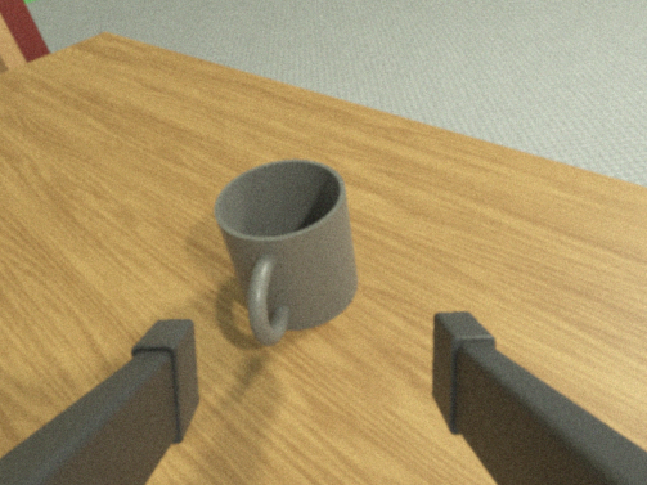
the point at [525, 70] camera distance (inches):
77.1
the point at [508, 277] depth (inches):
12.9
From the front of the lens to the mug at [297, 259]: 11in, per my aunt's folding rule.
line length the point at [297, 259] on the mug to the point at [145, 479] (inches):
7.3
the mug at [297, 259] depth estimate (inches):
11
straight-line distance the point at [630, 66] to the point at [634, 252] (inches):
75.4
